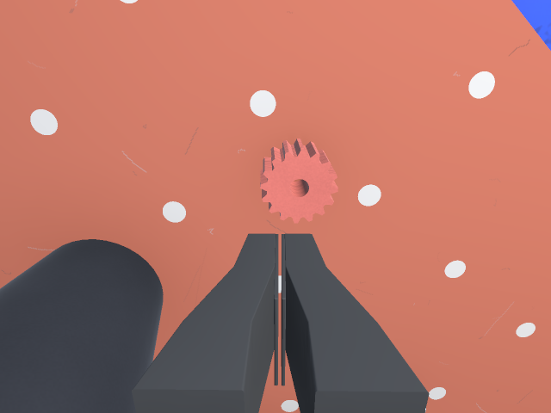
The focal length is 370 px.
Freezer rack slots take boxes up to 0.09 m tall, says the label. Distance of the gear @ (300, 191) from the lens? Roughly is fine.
Around 0.14 m.

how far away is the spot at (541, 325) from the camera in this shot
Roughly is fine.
It's 0.19 m away.

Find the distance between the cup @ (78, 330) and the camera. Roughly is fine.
About 0.11 m.

